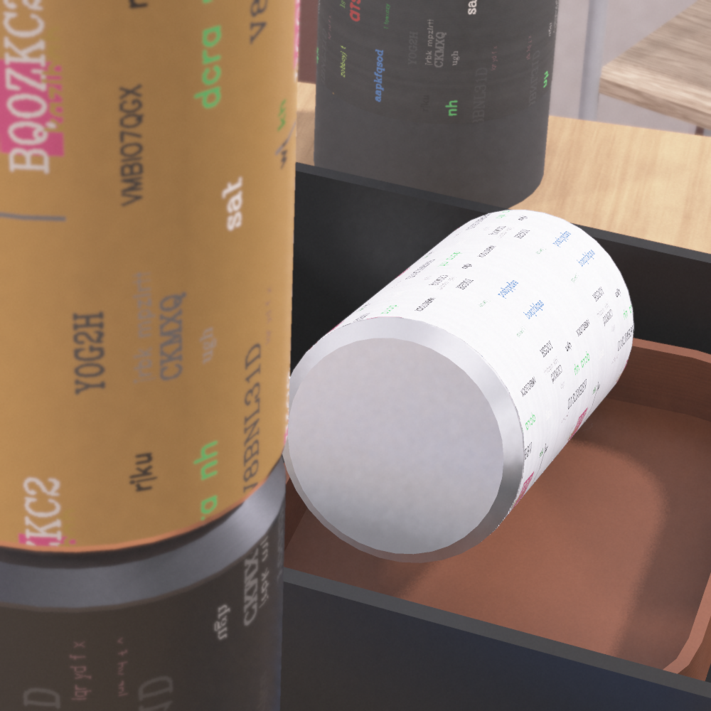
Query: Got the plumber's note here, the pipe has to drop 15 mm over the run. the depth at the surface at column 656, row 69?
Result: The camera is 1987 mm from the surface at column 656, row 69.
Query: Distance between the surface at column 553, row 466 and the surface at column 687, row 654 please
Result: It comes to 104 mm.
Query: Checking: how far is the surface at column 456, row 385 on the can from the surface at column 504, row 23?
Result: 289 mm
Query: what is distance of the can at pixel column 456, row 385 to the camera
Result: 630 mm or so.
